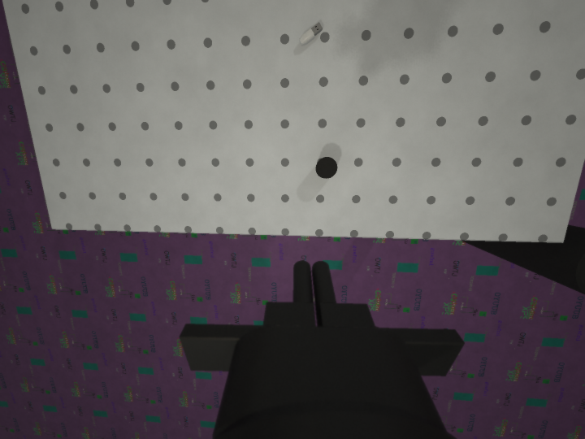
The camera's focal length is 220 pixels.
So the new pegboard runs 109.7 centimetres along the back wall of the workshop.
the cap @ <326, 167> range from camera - 28.5 centimetres
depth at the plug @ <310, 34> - 27.1 centimetres
